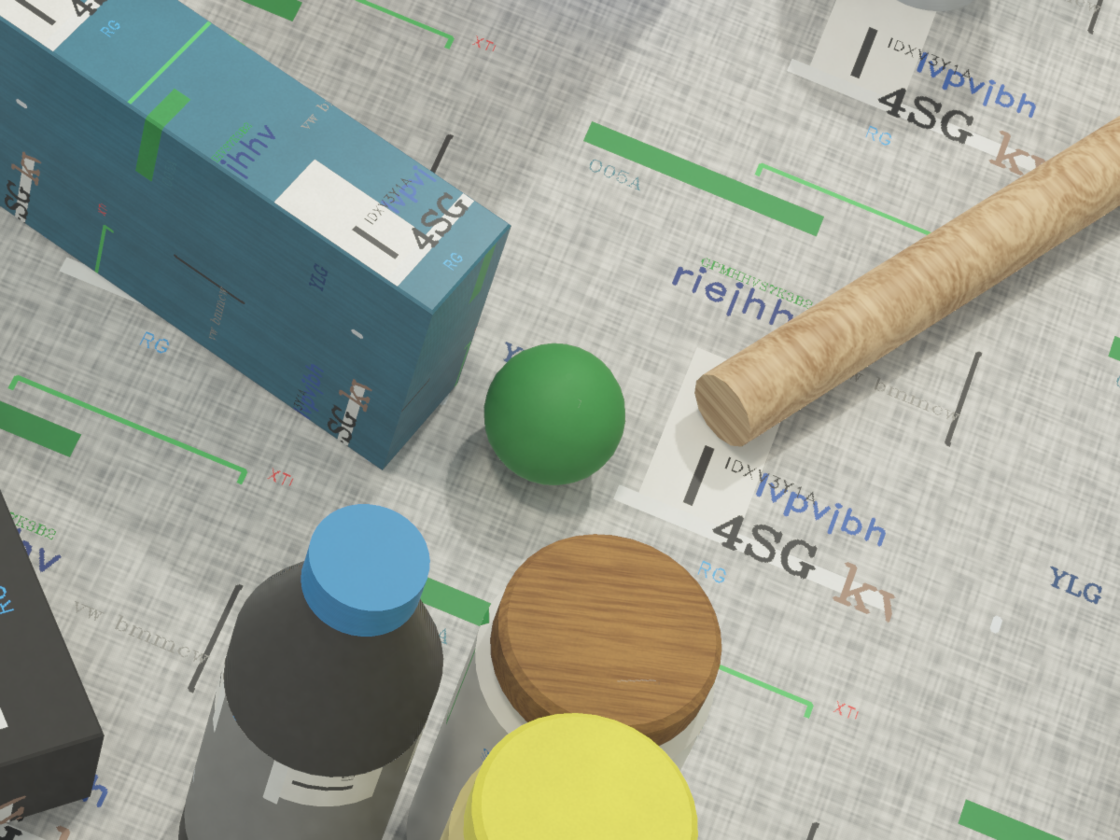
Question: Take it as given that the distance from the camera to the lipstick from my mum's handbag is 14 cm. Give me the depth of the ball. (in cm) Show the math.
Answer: True size ≈ 4.1 cm
Opposite edges: (484, 414), (624, 414)
Size in the image = 624 - 484 = 140 px
Focal length ≈ 3840 px
Distance from the camera = focal length * true size / size in the image = 3840 * 4.1 / 140 = 112.5 cm
